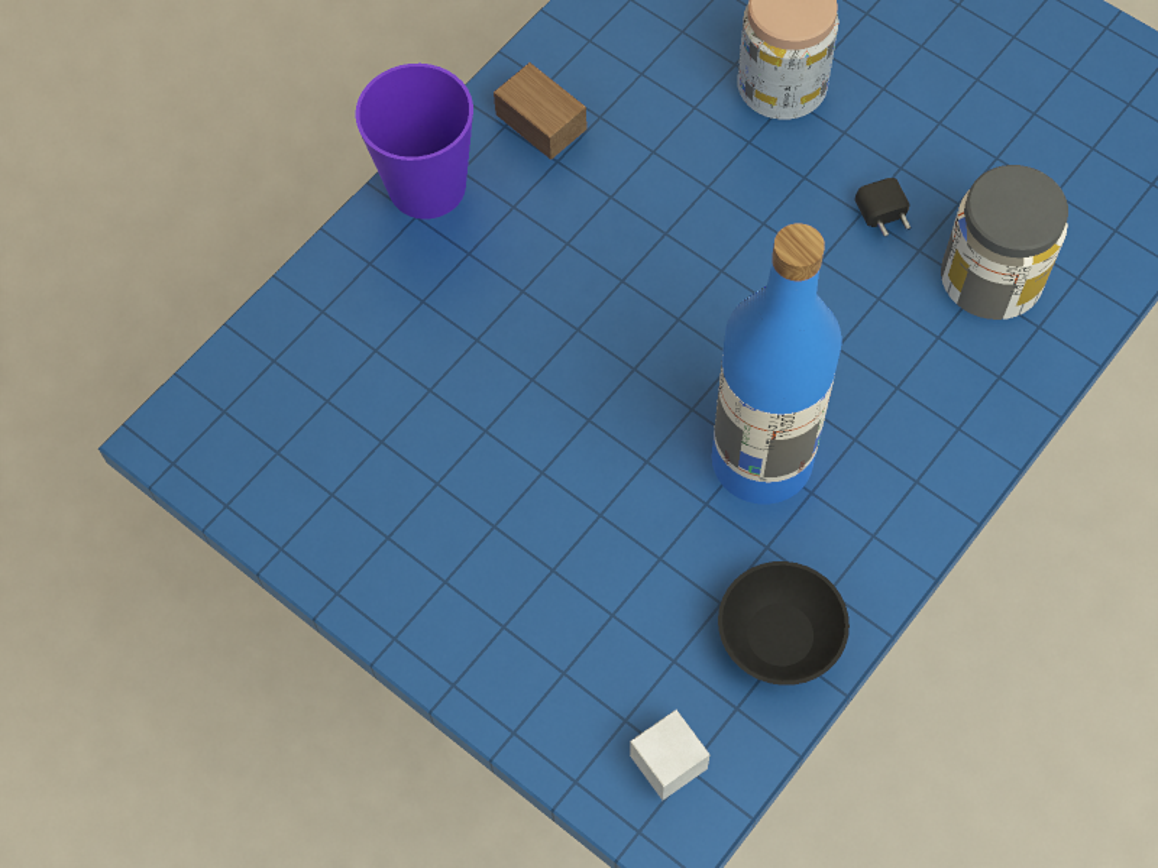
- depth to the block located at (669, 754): 120.2 centimetres
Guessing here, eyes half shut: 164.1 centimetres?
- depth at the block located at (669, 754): 120.2 centimetres
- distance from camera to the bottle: 114.7 centimetres
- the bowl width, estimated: 9 centimetres
